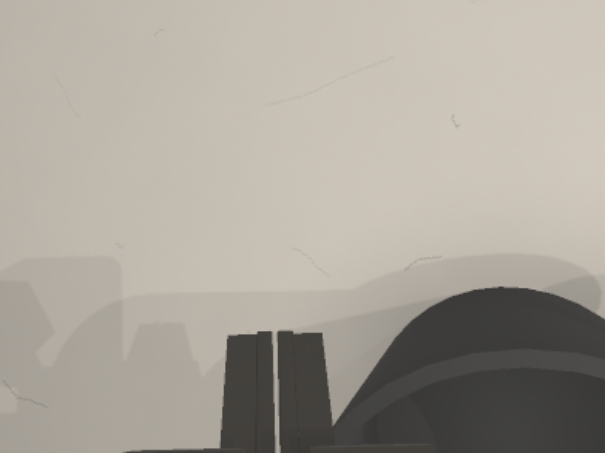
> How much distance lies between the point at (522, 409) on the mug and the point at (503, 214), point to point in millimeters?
~61 millimetres
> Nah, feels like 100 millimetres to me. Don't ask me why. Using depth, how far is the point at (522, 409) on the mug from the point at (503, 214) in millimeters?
My estimate is 61 millimetres.
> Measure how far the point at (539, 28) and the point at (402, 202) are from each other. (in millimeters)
That's roughly 71 millimetres.
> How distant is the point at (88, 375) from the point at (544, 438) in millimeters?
They're about 167 millimetres apart.
